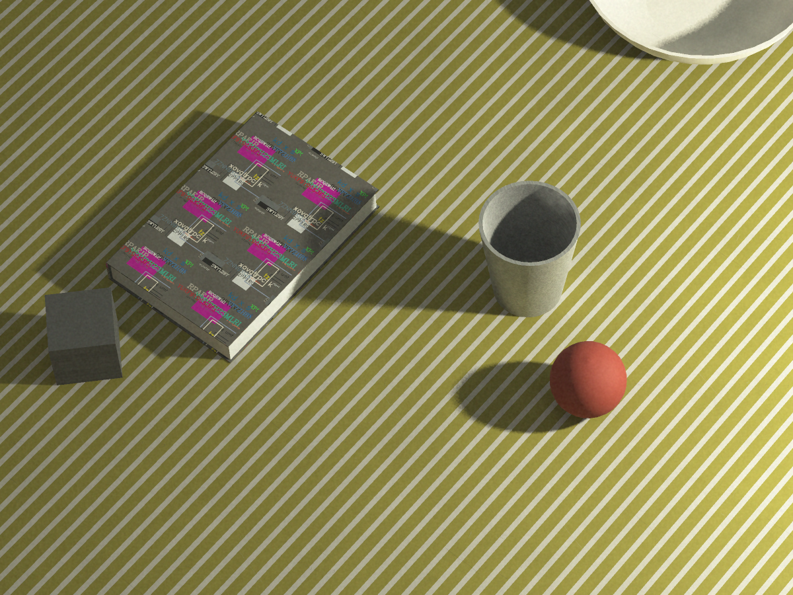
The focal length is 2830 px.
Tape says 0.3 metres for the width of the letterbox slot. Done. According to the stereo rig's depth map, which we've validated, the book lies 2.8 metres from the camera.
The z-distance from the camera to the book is 2.8 metres.
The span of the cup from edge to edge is 0.1 metres.
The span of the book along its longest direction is 0.2 metres.
